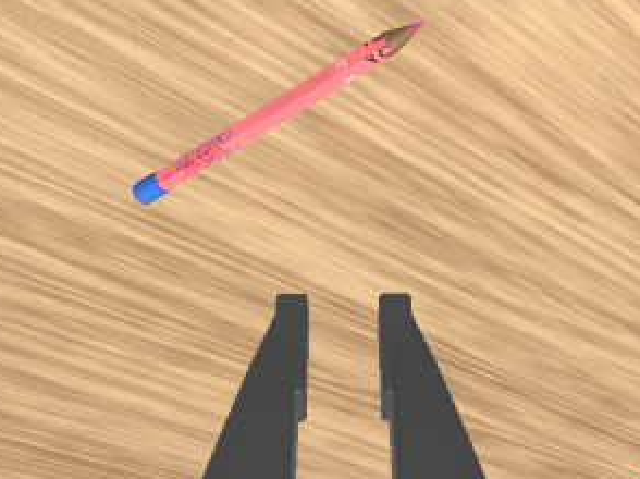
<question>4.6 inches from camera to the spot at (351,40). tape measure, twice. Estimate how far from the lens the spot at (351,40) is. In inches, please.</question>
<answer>4.6 inches</answer>
